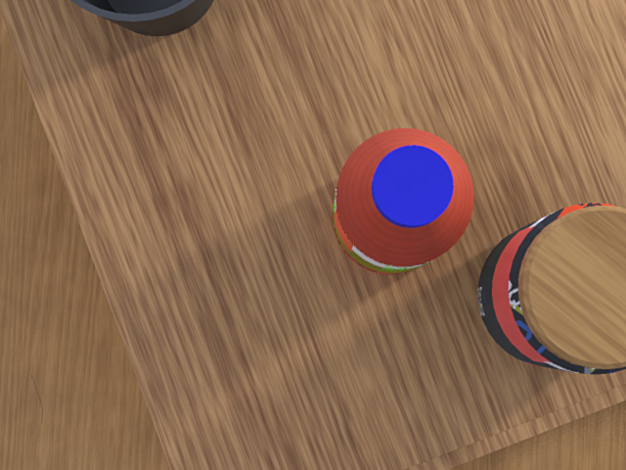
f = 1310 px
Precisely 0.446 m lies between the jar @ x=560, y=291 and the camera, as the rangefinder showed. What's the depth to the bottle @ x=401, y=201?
0.434 m
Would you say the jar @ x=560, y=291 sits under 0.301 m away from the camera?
no
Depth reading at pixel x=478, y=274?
0.556 m
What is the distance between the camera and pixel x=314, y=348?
0.554 m
